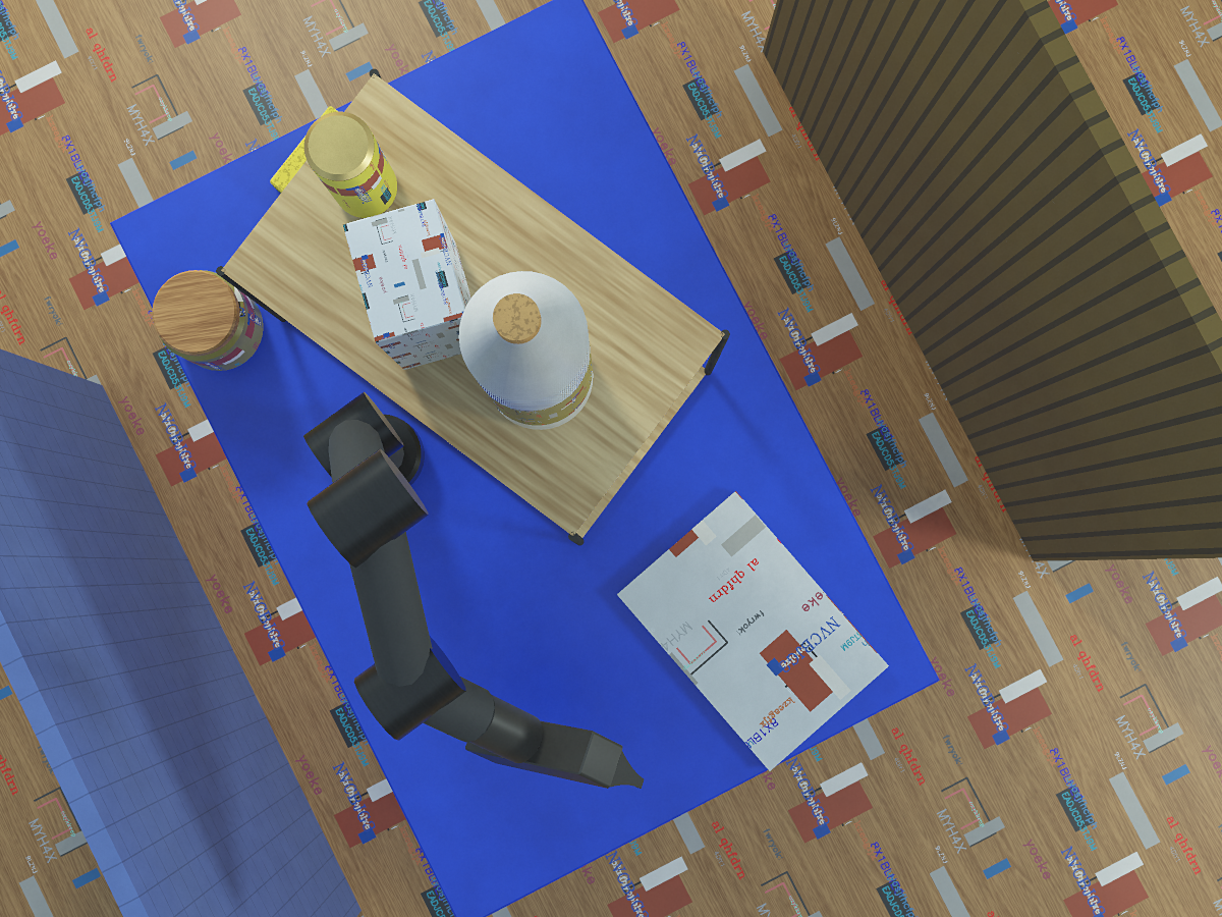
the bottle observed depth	102.3 centimeters.
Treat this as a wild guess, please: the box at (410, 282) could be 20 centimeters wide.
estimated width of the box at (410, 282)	7.5 centimeters.
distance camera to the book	152.6 centimeters.
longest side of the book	22.3 centimeters.
